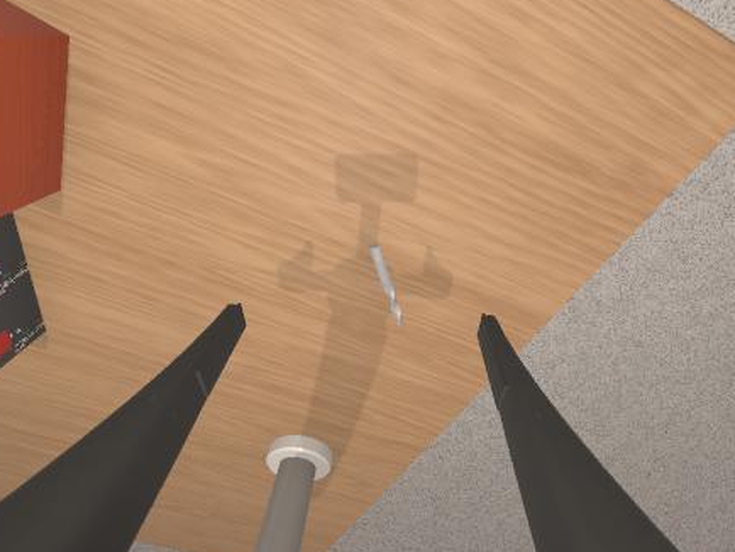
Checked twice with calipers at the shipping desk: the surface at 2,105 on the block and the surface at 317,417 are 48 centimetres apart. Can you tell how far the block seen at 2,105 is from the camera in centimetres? That's 25.9 cm.
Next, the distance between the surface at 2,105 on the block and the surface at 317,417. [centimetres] It comes to 48 cm.
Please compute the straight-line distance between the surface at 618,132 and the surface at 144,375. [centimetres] Straight line: 63.6 cm.
